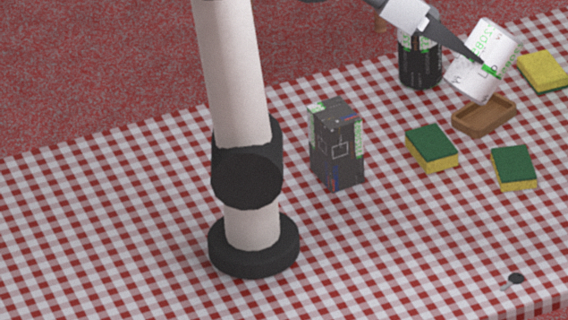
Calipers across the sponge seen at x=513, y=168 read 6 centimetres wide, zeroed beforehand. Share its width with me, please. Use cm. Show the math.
Real size = 6.0 cm (given)
No estimate is needed, so the answer is 6.0 cm.
